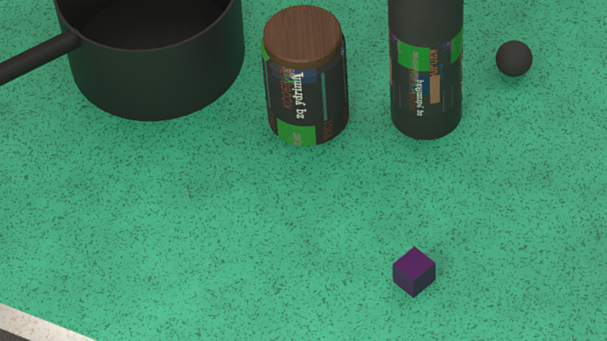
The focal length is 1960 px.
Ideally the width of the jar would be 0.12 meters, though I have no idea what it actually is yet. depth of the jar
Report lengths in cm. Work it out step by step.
Physical span ≈ 8.6 cm
Edges: (264, 77), (347, 73)
Apparent span = sqrt((347 - 264)^2 + (77 - 73)^2) = 83 px
Distance from the camera = focal length * physical span / apparent span = 1960 * 8.6 / 83 = 203.1 cm
